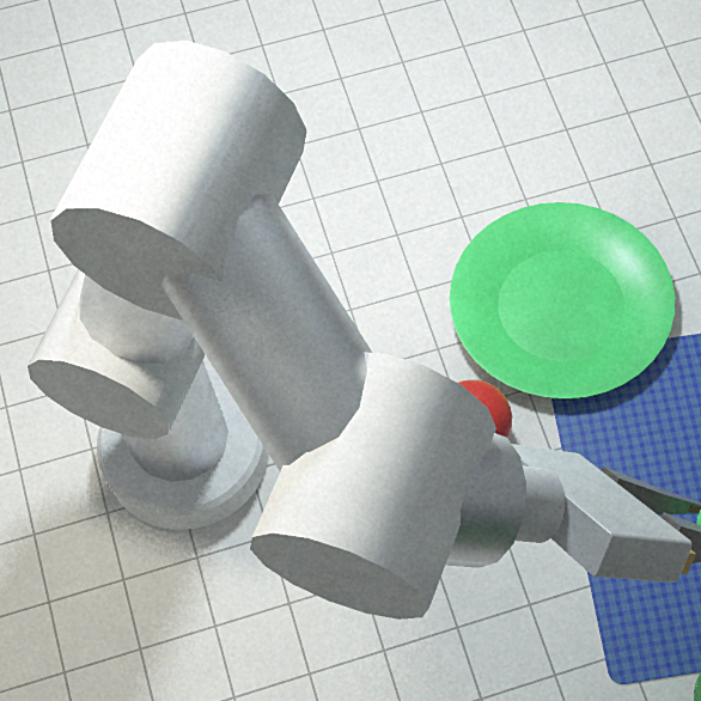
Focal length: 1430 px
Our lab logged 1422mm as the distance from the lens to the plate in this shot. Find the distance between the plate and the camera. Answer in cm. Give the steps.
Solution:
Depth ≈ 142.2 cm, as given
So the depth is 142.2 cm.
